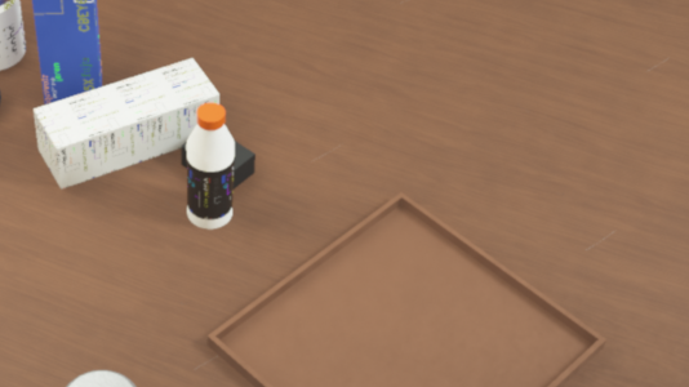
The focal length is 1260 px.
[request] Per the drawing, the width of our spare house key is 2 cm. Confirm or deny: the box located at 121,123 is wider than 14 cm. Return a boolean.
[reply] false
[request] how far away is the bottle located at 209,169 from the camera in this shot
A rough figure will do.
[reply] ~135 cm
